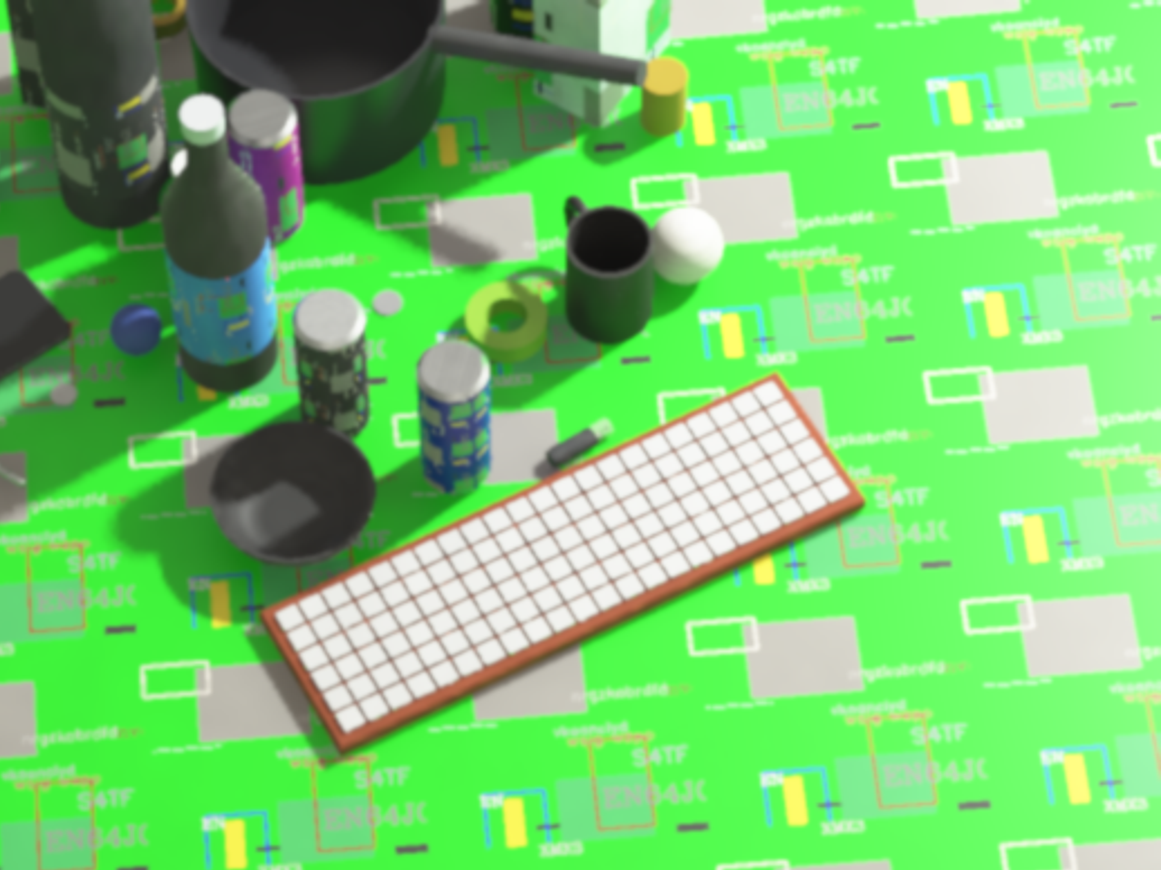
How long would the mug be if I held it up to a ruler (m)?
It measures roughly 0.1 m.

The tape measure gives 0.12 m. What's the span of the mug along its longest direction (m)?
0.12 m, as you mentioned.

